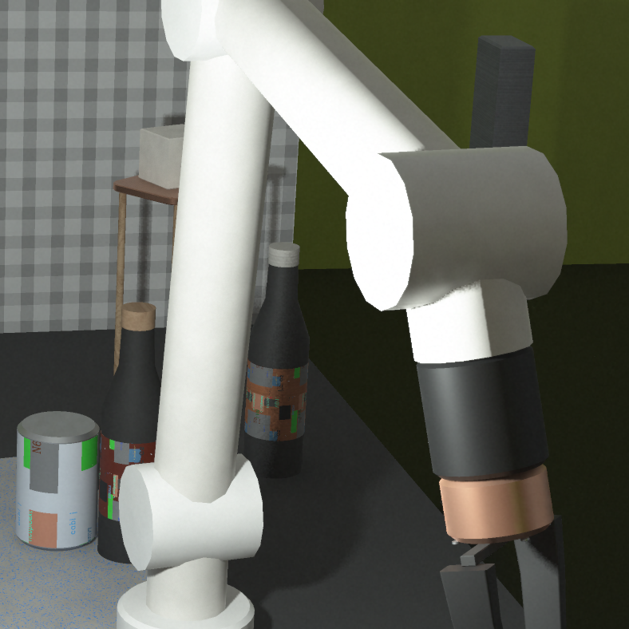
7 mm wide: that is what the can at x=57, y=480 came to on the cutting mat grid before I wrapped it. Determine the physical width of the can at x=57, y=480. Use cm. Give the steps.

7 mm can't be right, so I'll go by the picture.
Depth: about 189.4 cm
Edges: (16, 480), (97, 481)
Apparent size = sqrt((97 - 16)^2 + (481 - 480)^2) = 81 px
Focal length: about 2110 px
Real size = depth * apparent size / focal length = 189.4 * 81 / 2110 = 7.3 cm
